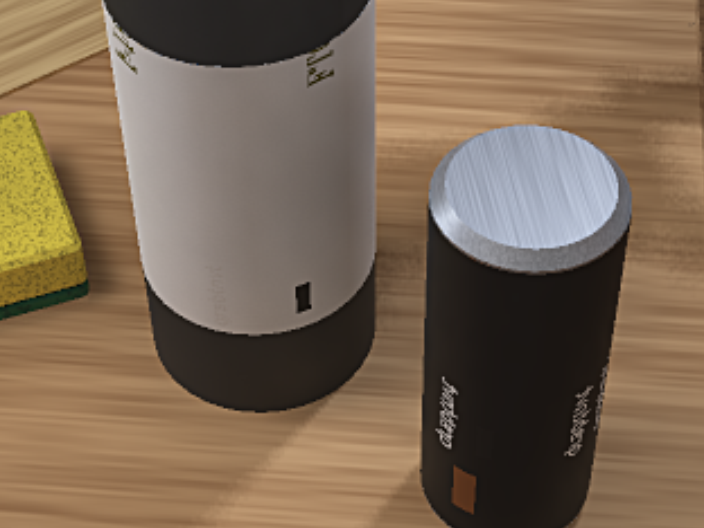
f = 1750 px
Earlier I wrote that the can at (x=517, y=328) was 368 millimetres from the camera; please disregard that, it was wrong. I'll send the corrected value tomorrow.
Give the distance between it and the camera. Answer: 457 millimetres
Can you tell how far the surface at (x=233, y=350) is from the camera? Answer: 551 millimetres
